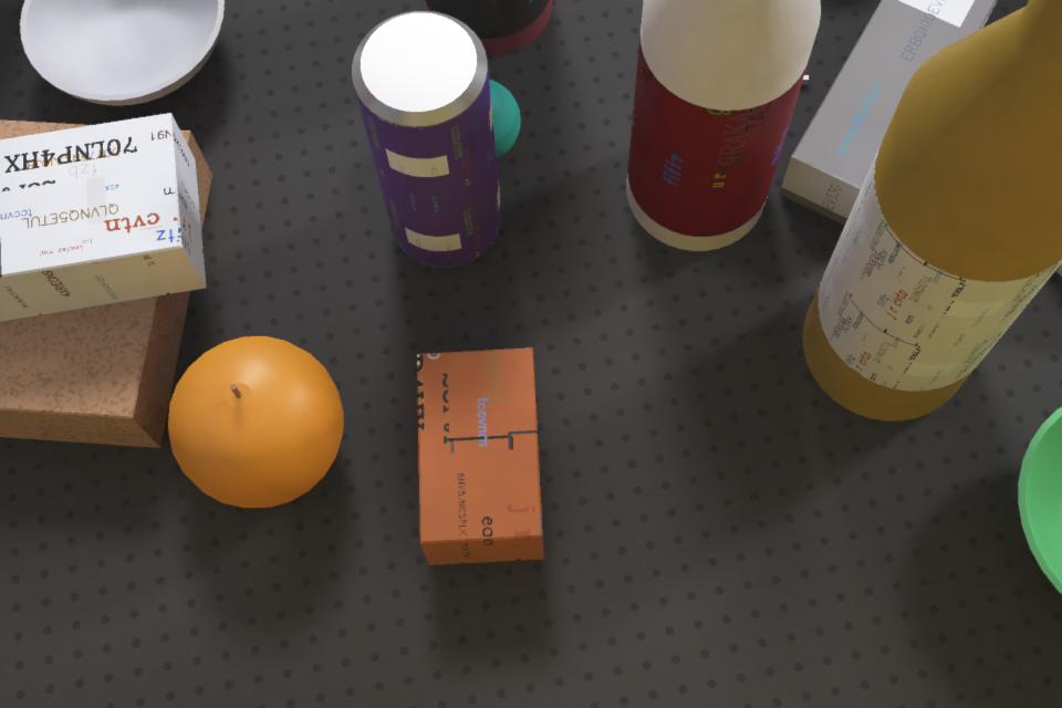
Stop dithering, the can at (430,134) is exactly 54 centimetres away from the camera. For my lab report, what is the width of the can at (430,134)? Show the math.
Depth = 54.0 cm, as given
Opposite edges: (372, 154), (493, 124)
Apparent span = √((493 - 372)² + (154 - 124)²) = 125 px
Focal length ≈ 1320 px
Physical span = depth · apparent span / focal length = 54.0 · 125 / 1320 = 5.1 cm
